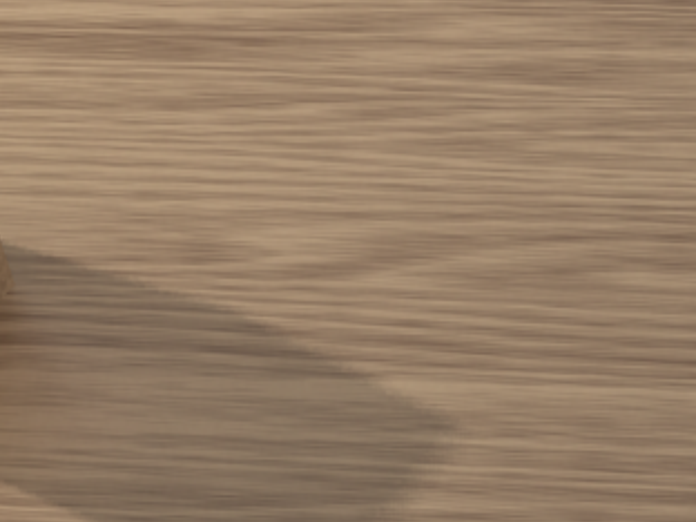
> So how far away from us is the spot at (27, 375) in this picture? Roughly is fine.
~53 centimeters
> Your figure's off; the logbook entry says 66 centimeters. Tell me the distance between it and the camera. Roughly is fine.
66 centimeters
